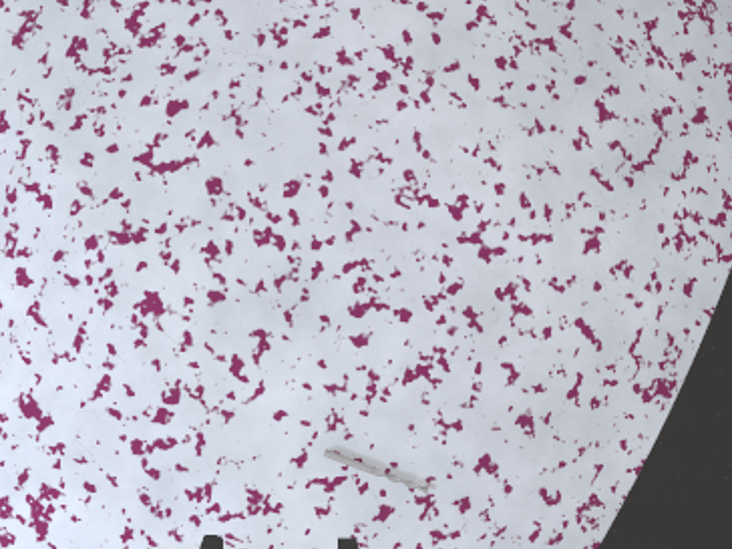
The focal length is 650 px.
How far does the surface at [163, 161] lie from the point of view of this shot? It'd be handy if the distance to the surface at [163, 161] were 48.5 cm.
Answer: 39.8 cm
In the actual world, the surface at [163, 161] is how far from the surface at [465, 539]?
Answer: 32.3 cm
